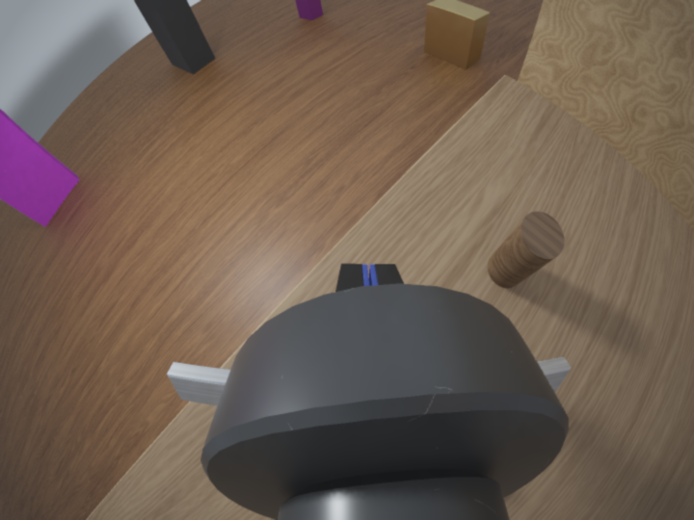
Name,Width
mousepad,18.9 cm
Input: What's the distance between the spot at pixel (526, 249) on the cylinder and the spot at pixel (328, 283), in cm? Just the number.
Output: 13.4
